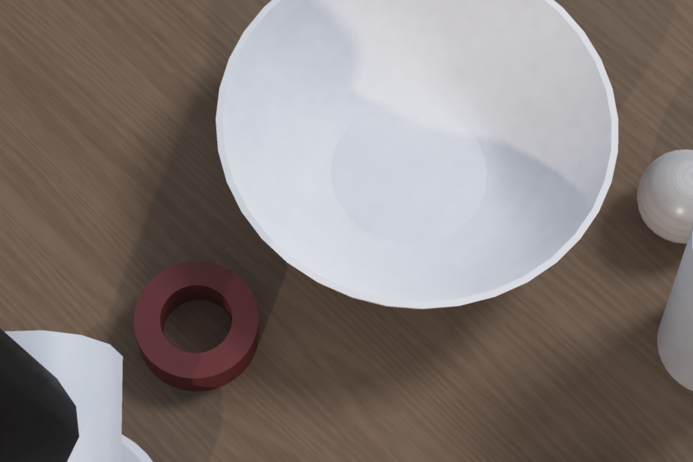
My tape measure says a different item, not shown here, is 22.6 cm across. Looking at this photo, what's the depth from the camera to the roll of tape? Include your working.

True size: about 5.4 cm
Edges: (136, 337), (258, 315)
Size in pixels = sqrt((258 - 136)^2 + (337 - 315)^2) = 124 px
Focal length: about 1600 px
Depth = focal length * true size / size in pixels = 1600 * 5.4 / 124 = 69.7 cm
